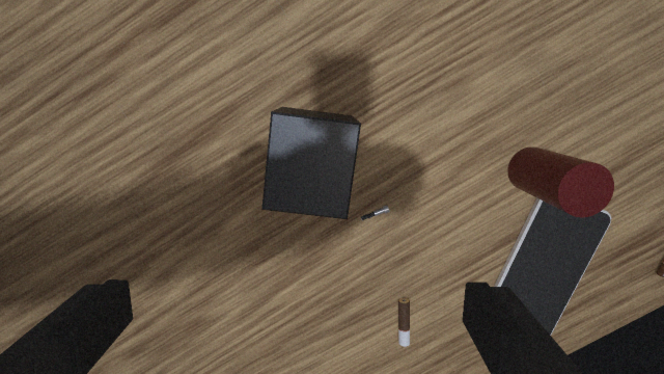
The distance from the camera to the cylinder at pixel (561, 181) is 0.28 m.
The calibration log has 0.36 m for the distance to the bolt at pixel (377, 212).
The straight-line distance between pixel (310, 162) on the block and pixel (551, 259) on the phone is 0.25 m.
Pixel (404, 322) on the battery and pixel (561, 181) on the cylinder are 0.18 m apart.
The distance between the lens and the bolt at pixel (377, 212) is 0.36 m.
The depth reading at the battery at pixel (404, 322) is 0.38 m.
